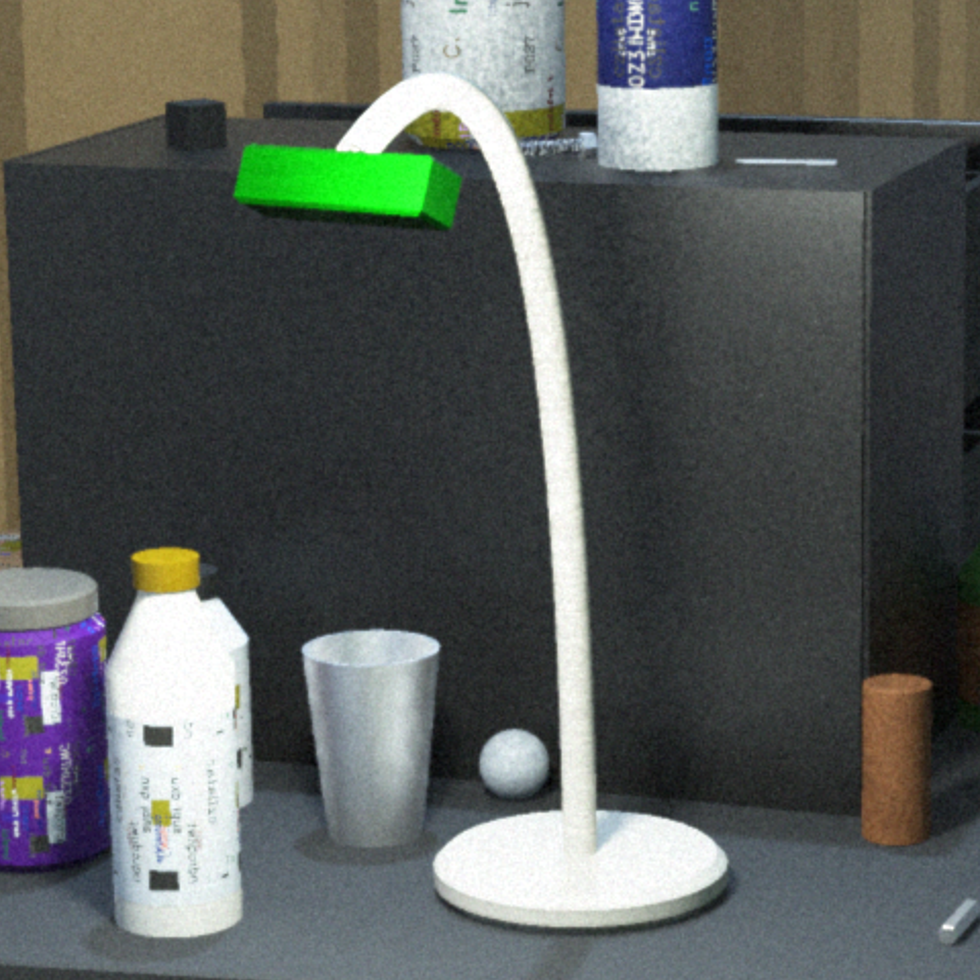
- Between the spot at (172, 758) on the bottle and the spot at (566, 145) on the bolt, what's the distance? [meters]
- 0.41 metres
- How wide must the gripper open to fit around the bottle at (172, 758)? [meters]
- 0.06 metres
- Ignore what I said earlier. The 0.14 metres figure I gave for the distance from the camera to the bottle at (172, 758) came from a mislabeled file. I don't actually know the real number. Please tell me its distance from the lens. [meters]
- 1.7 metres
